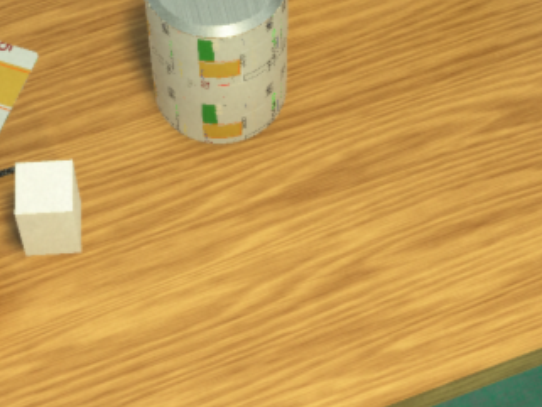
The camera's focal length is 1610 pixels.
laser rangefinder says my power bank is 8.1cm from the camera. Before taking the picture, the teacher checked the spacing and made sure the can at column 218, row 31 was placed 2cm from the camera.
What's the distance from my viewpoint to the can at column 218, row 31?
Roughly 79.6cm. The 2cm figure must have the wrong number or unit.
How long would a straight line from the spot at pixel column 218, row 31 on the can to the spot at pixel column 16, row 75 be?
Around 16.6cm
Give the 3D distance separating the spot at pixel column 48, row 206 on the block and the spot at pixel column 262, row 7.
Around 14.8cm
